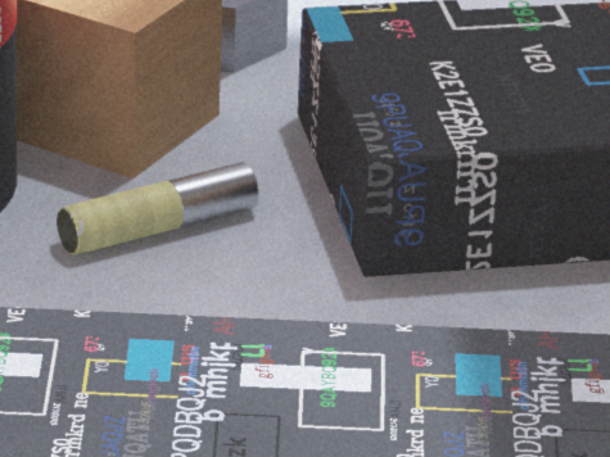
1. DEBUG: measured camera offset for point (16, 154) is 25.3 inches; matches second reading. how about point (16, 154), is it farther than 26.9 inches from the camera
no
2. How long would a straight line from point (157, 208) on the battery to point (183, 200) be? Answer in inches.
about 0.2 inches
